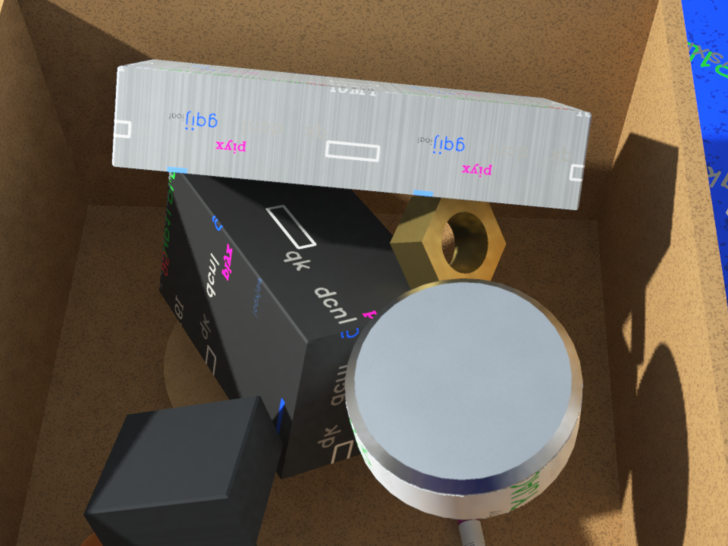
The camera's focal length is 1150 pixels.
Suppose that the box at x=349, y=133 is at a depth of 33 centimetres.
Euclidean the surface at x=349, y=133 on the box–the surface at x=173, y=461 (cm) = 10.7
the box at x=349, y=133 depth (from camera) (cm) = 33
